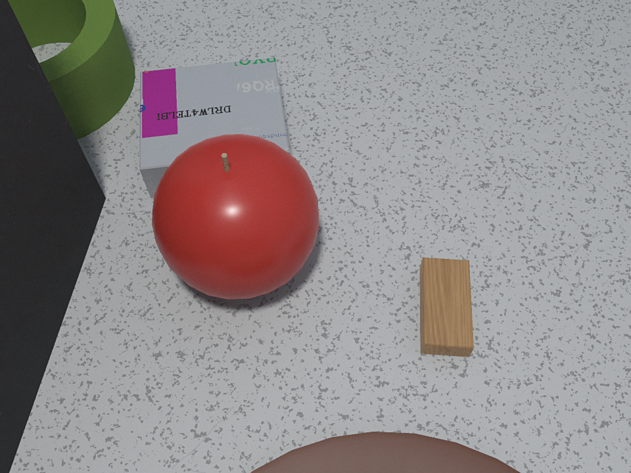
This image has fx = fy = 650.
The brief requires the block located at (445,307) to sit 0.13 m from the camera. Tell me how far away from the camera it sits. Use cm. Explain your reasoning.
Real span ≈ 2.5 cm
Opposite edges: (420, 307), (471, 307)
Apparent span = 471 - 420 = 51 px
Distance from the camera = focal length * real span / apparent span = 650 * 2.5 / 51 = 31.9 cm
